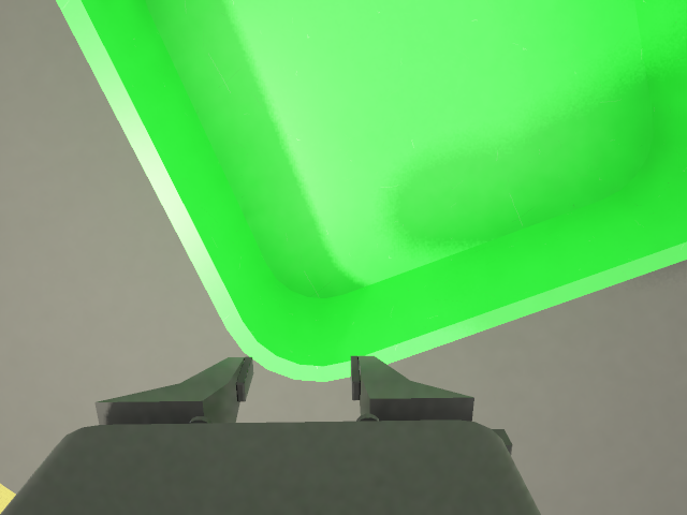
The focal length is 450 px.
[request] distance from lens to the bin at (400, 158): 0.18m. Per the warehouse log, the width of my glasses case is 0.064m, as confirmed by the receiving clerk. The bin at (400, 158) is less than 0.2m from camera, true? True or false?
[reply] true
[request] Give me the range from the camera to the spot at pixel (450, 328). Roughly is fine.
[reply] The distance between the lens and the spot at pixel (450, 328) is 0.14m.
